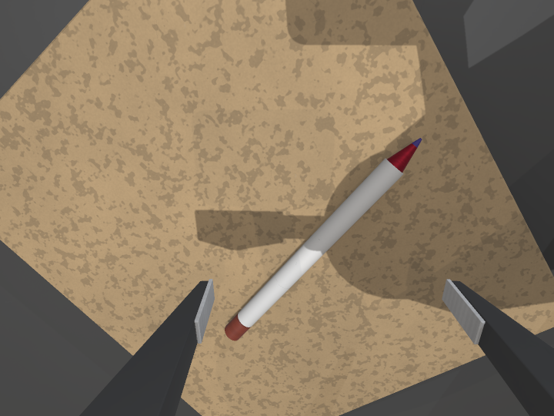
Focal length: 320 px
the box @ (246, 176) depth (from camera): 12.3 centimeters
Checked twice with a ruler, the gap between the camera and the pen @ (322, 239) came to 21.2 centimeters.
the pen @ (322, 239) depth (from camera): 21.2 centimeters
